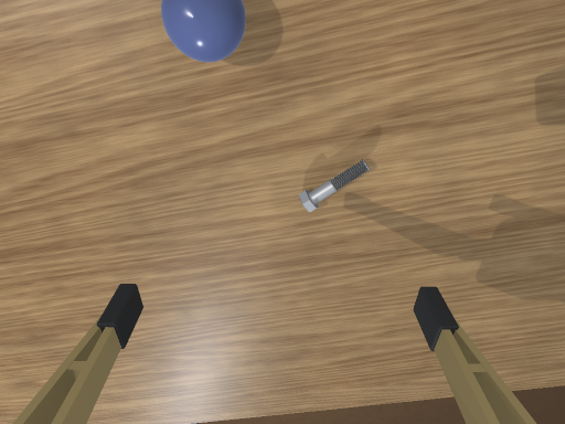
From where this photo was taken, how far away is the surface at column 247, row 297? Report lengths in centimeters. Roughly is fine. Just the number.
31

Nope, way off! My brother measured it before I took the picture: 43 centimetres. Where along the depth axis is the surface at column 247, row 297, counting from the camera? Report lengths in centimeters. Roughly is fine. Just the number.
43

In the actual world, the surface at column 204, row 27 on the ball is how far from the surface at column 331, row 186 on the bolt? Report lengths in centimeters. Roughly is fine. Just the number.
17

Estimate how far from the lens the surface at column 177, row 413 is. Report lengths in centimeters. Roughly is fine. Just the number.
59

